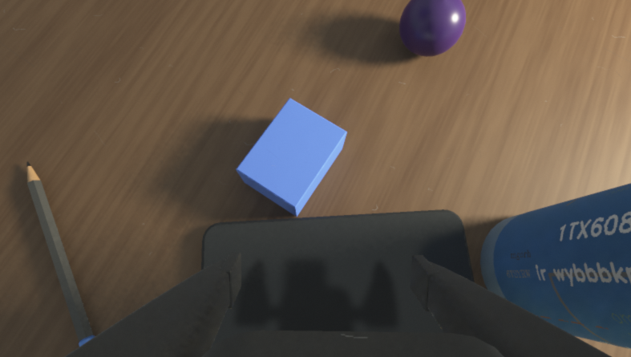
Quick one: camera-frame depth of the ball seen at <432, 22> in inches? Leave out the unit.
8.3
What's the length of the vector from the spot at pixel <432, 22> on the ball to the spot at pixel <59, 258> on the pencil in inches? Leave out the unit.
10.6
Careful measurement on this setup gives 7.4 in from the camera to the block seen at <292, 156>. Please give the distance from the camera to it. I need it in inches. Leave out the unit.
7.4
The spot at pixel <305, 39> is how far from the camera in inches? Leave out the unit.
9.6
